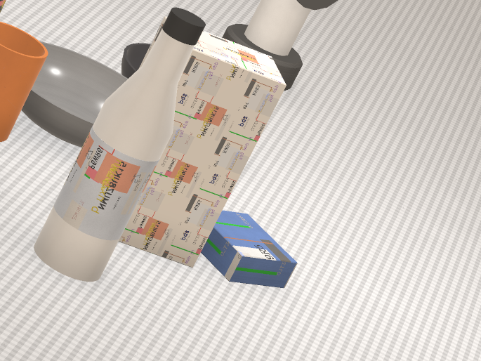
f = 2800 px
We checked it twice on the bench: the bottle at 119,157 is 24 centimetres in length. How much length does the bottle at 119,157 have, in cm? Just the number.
24
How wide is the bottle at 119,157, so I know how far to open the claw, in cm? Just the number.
6
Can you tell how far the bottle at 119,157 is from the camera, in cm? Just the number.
226
